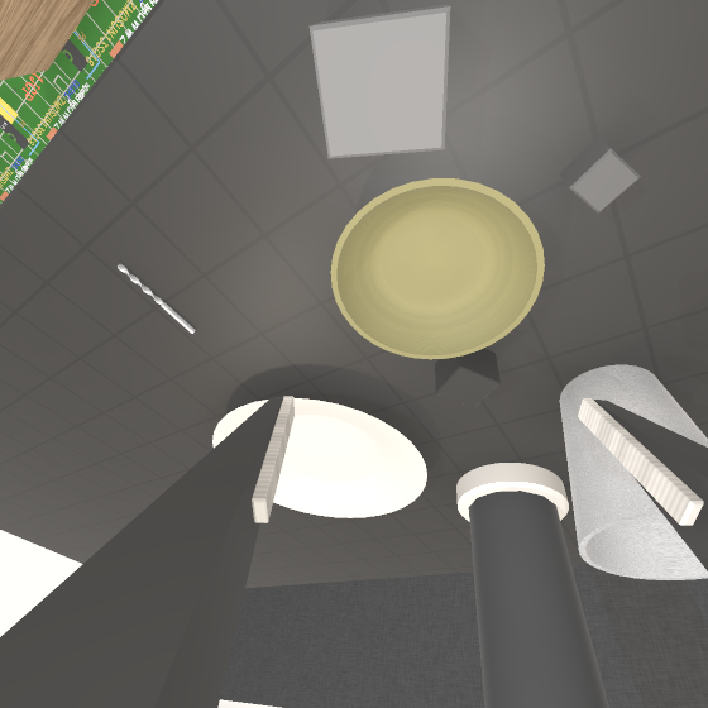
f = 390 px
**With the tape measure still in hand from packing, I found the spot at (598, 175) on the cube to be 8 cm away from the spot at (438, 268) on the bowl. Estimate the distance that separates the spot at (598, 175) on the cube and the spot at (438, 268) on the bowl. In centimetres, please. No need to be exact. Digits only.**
8

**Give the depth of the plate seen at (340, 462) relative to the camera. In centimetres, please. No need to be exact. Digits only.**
36

